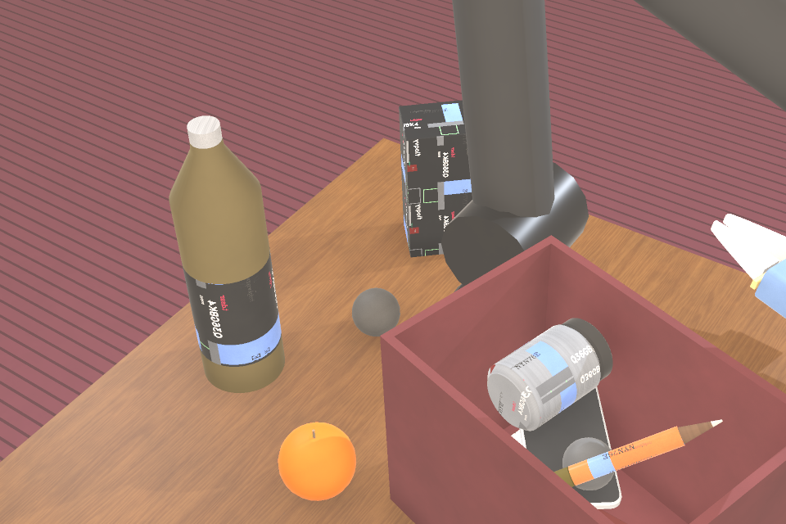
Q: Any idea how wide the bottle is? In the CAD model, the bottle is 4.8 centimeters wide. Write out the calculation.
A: True size ≈ 4.8 cm (given)
Answer: 4.8 cm
